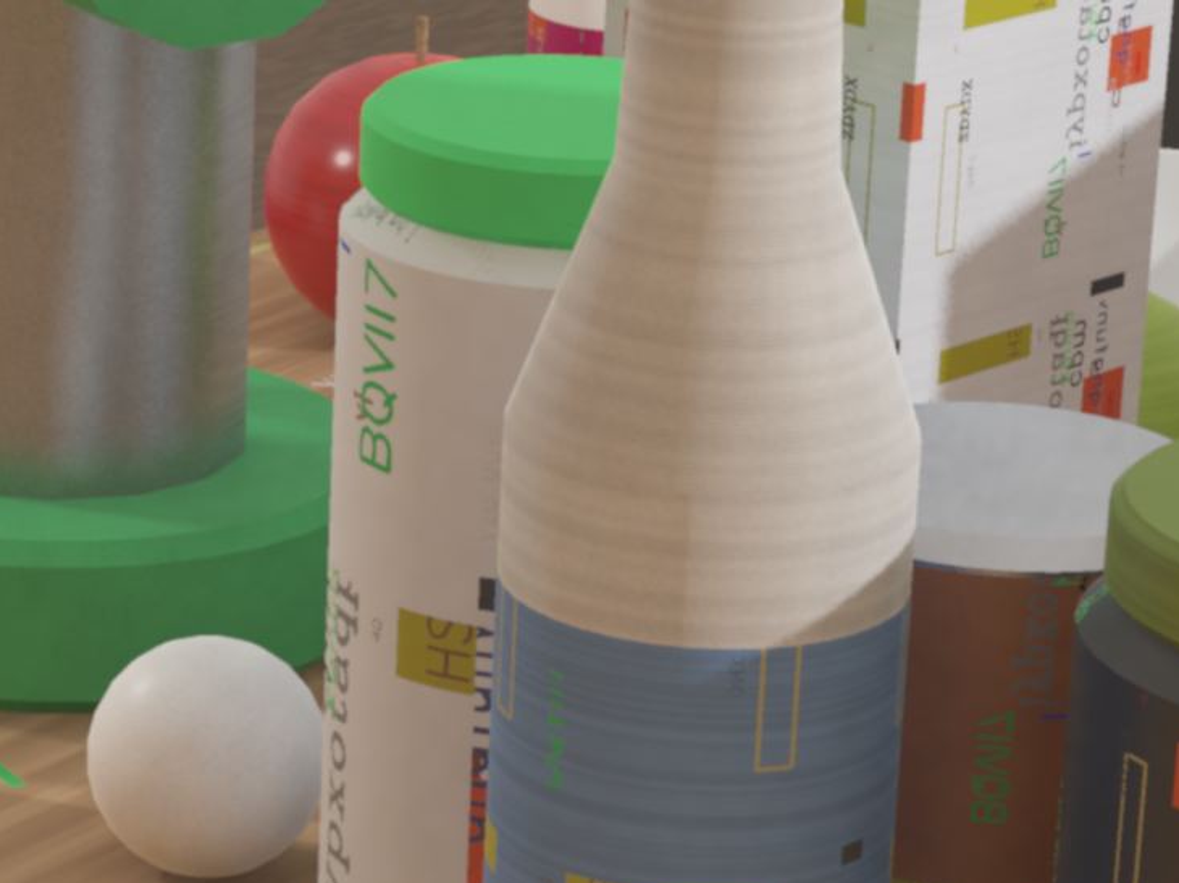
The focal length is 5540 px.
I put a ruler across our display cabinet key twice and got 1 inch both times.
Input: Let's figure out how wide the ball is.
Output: It measures about 1.6 inches.
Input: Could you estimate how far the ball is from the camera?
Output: It's 37.8 inches away.
